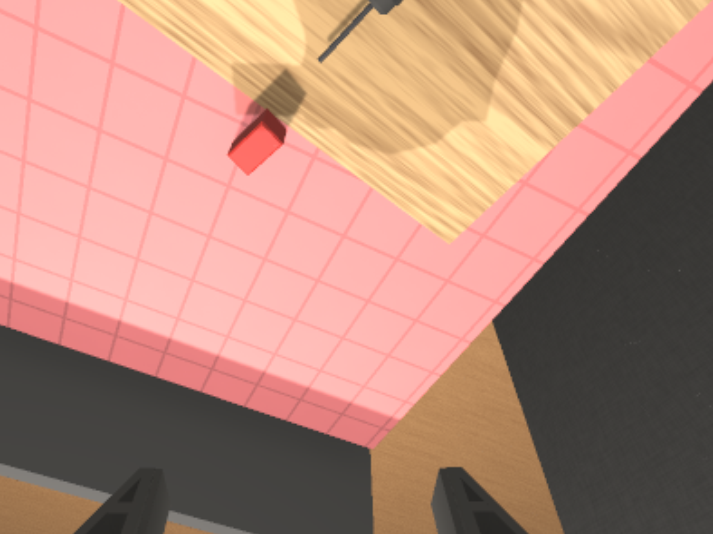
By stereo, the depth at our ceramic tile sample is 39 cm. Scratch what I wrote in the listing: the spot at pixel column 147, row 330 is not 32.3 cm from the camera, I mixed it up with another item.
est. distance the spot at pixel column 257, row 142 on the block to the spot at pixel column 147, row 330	24.1 cm
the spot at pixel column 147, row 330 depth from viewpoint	48.9 cm
